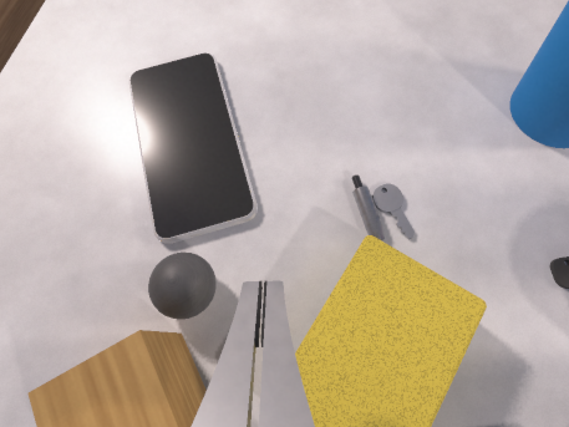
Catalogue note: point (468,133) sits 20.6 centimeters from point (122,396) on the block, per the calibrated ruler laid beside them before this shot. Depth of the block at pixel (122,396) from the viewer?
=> 12.3 centimeters
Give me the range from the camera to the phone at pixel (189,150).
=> 20.2 centimeters
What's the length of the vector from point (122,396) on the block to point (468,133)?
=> 20.6 centimeters
